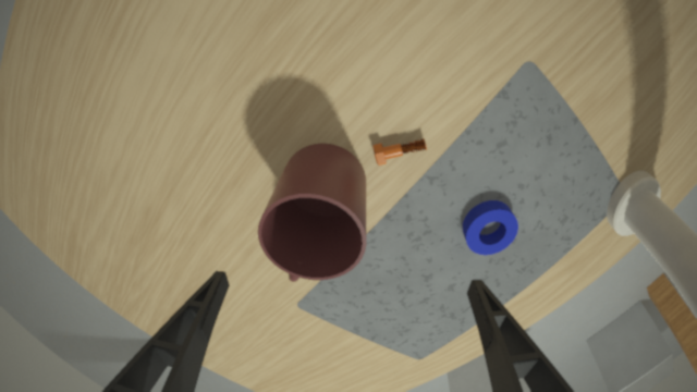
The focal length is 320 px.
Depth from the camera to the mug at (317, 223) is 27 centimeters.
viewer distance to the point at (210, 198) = 28.1 centimeters
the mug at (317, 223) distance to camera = 27 centimeters
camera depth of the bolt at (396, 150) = 23.7 centimeters
